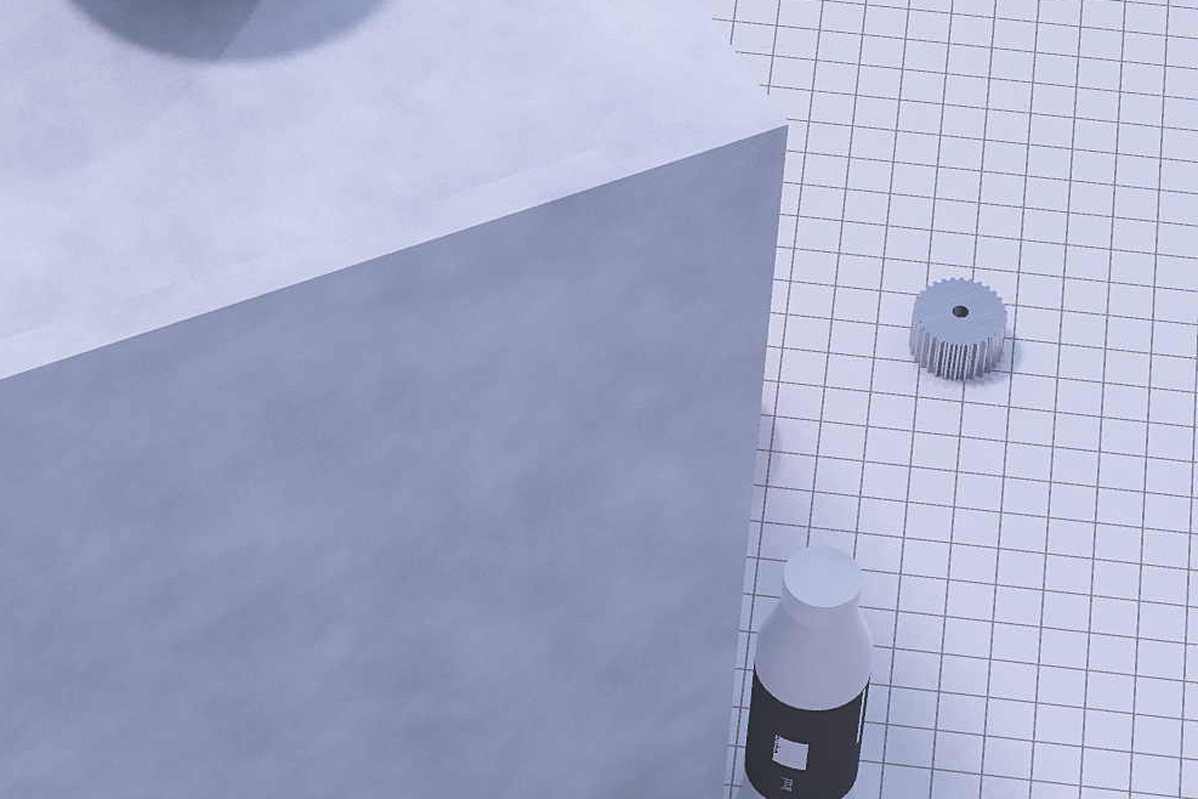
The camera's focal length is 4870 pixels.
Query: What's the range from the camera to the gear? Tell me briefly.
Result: I'd say 6.8 feet.
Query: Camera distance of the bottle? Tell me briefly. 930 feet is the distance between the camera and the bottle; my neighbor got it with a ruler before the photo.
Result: 930 feet can't be right. It looks like about 6.1 feet.
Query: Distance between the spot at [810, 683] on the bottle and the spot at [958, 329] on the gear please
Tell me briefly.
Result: I get 0.9 feet.
